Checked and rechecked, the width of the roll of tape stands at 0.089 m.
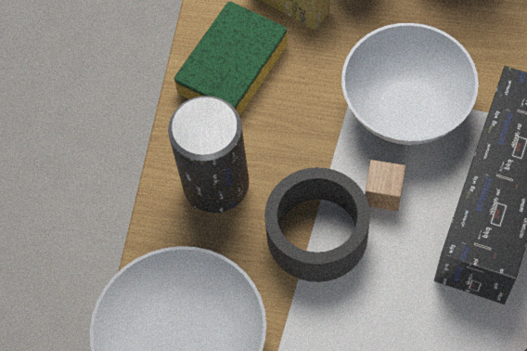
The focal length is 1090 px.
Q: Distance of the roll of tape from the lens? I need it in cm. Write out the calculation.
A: True size ~ 8.9 cm (as stated)
Opposite edges: (265, 224), (368, 224)
Apparent size = 368 - 265 = 103 px
Distance = focal length * true size / apparent size = 1090 * 8.9 / 103 = 94.2 cm
